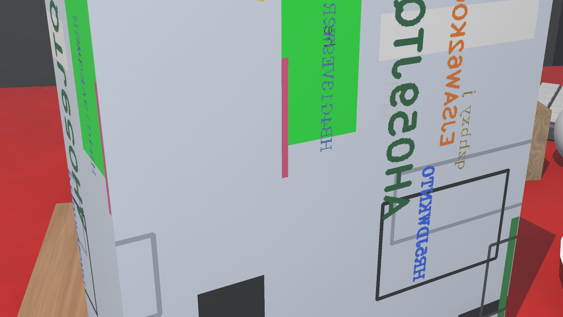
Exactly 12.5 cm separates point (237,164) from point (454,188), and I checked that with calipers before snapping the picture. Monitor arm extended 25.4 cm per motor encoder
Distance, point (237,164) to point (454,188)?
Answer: 12.5 cm.
